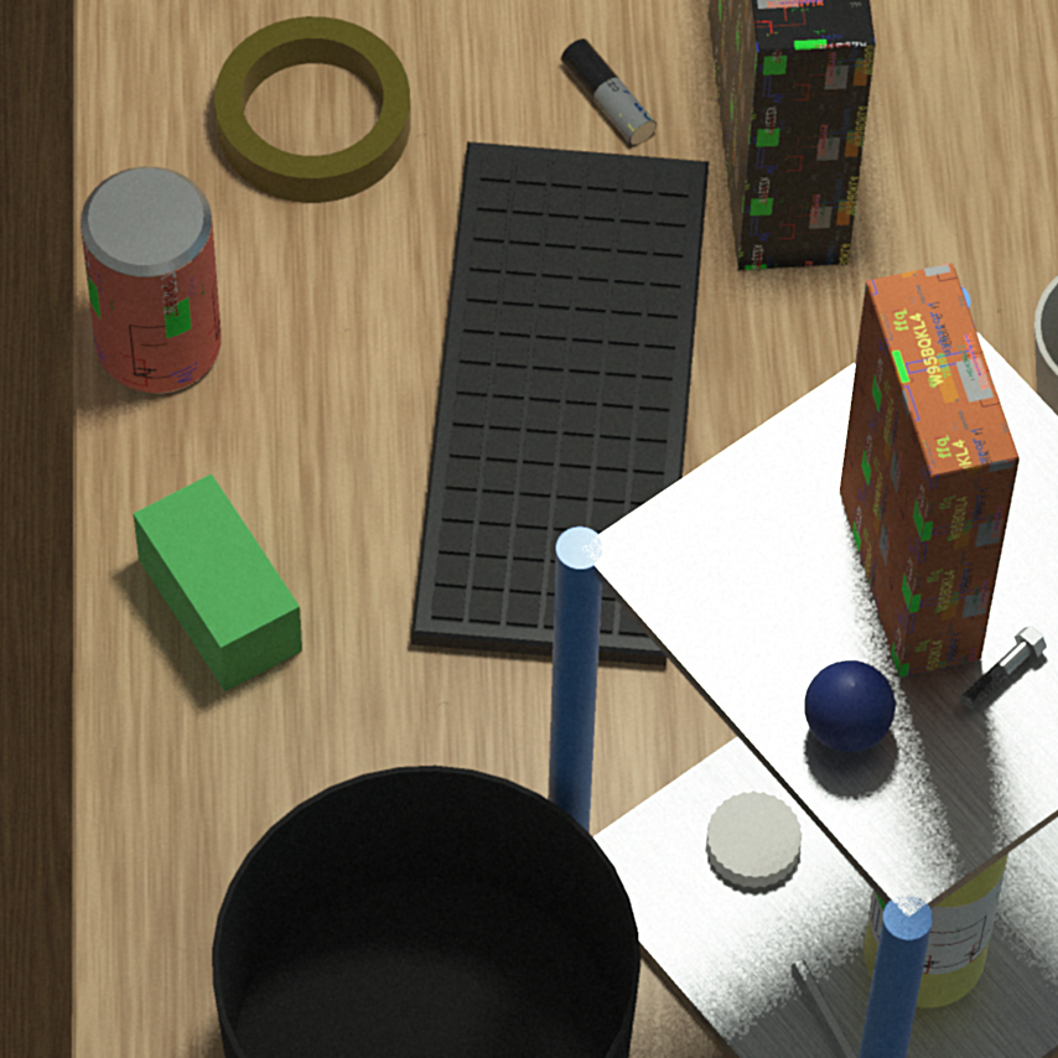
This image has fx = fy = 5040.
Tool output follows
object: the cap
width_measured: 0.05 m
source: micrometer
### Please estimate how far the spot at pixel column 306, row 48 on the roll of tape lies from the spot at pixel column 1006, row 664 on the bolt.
around 0.75 m

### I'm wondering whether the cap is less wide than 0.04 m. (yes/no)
no

